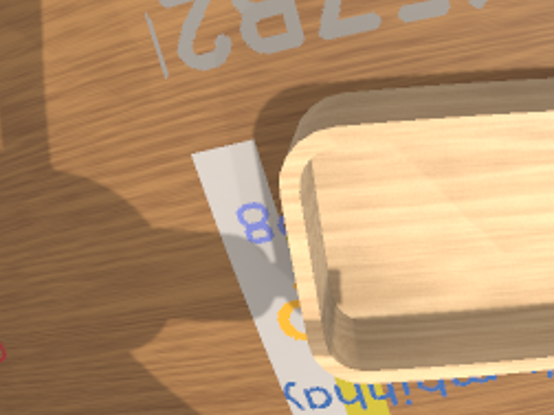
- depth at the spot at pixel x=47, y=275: 22.7 cm
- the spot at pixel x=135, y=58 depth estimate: 18.7 cm
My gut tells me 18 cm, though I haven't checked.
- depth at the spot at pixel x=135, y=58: 18.7 cm
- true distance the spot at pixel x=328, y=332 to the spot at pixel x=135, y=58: 9.7 cm
